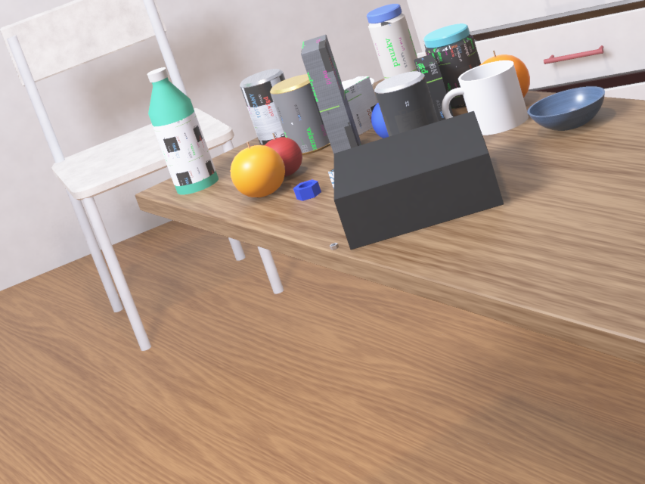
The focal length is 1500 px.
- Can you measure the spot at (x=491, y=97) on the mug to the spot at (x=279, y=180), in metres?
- The distance is about 0.33 m.
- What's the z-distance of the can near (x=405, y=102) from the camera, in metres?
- I'd estimate 2.1 m.
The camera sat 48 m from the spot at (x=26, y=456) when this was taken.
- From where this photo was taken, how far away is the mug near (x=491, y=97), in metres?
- I'd say 2.11 m.
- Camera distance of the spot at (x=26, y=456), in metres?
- Roughly 3.47 m. The 48 m figure must have the wrong number or unit.
